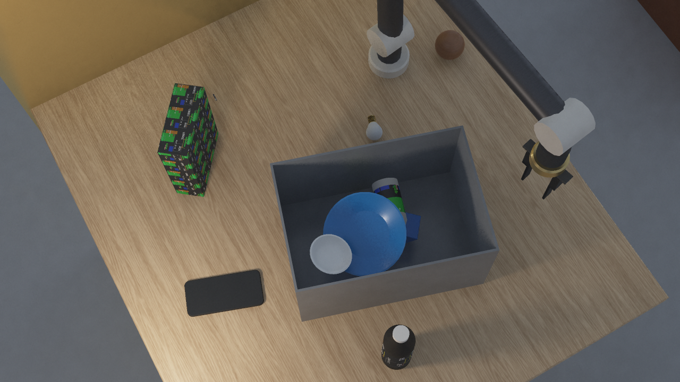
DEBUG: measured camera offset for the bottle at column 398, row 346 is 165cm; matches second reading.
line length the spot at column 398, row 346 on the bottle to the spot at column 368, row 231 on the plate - 23cm
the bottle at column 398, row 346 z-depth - 165cm
